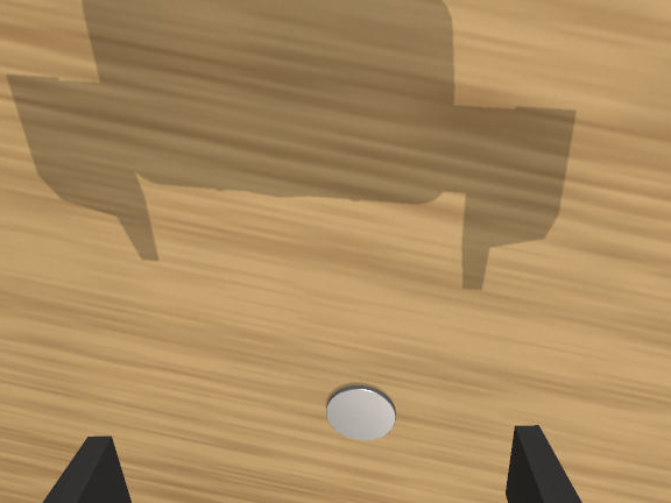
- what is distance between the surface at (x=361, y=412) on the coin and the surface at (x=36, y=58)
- 0.135 meters
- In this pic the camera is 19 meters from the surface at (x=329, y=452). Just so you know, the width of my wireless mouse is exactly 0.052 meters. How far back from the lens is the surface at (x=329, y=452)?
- 19 meters can't be right. It looks like about 0.188 meters.
